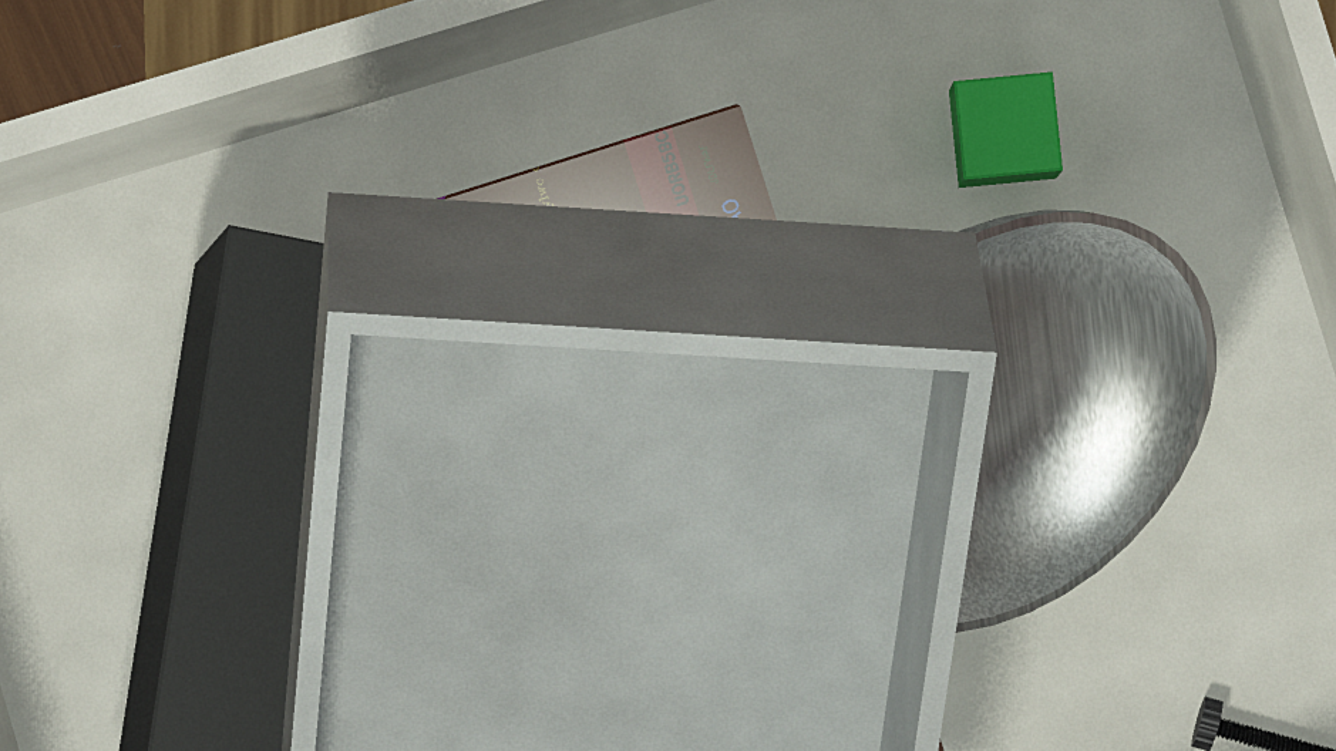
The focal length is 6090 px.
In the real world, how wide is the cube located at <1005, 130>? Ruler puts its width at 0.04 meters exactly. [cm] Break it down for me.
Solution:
Physical span ≈ 4.0 cm (given)
No estimate is needed, so the answer is 4.0 cm.
